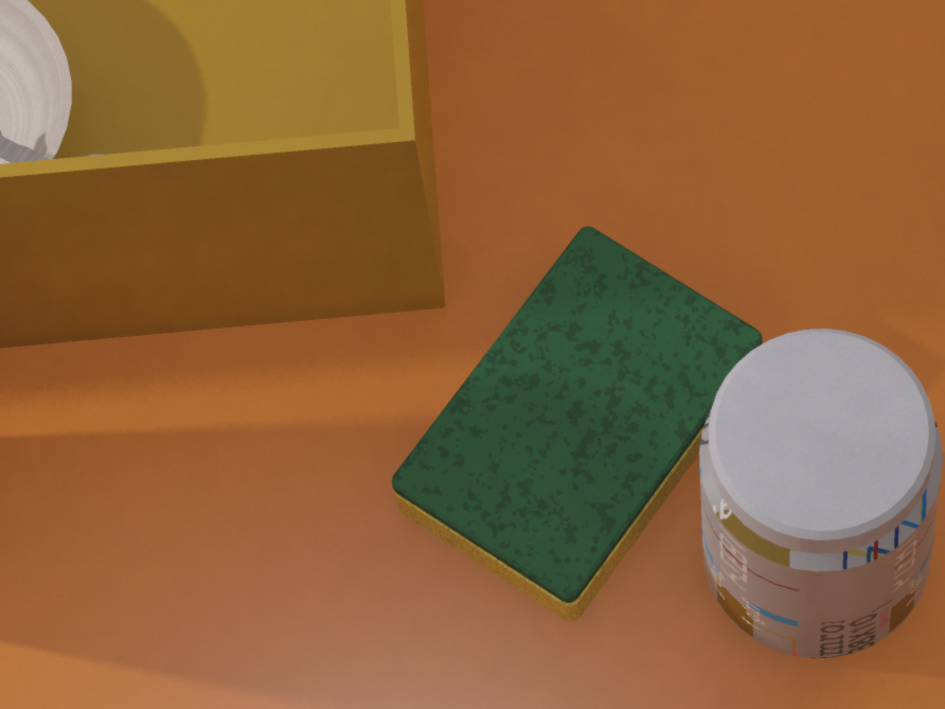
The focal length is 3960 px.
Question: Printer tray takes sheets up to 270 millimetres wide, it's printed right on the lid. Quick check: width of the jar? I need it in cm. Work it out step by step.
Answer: Distance ≈ 111.5 cm
Endpoints: (701, 493), (938, 493)
Apparent size = 938 - 701 = 237 px
Real size = distance * apparent size / focal length = 111.5 * 237 / 3960 = 6.7 cm
